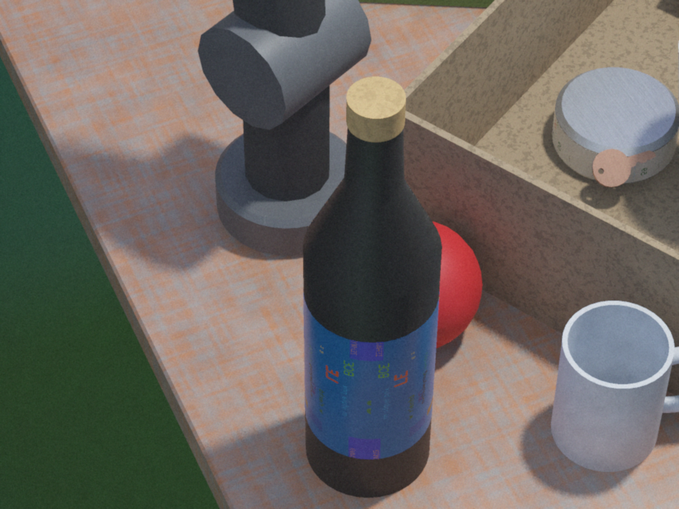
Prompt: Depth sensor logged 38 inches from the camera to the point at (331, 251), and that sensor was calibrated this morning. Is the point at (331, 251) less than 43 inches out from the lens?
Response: yes

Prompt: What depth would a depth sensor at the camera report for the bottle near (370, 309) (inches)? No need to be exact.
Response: 38

